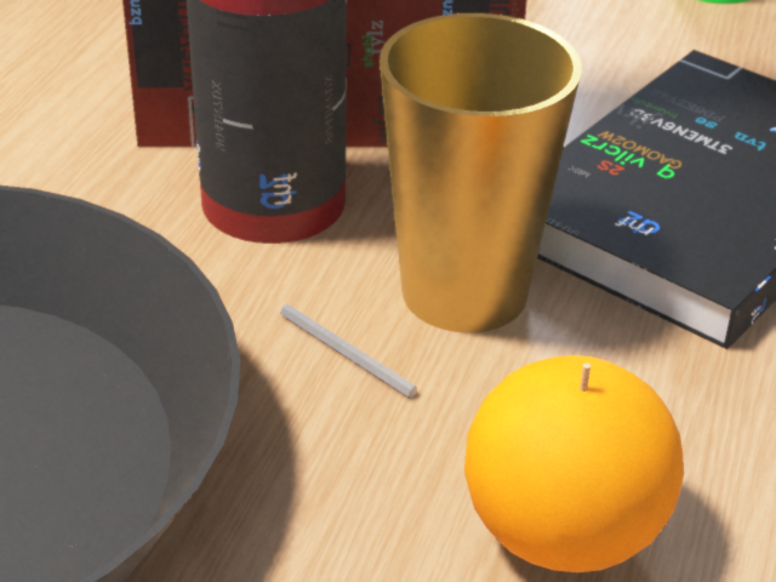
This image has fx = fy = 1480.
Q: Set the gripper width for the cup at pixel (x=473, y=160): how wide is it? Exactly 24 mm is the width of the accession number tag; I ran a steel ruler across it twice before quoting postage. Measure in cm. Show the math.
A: Distance ~ 56.7 cm
Endpoints: (388, 152), (552, 191)
Apparent size = sqrt((552 - 388)**2 + (191 - 152)**2) = 169 px
True size = distance * apparent size / focal length = 56.7 * 169 / 1480 = 6.5 cm
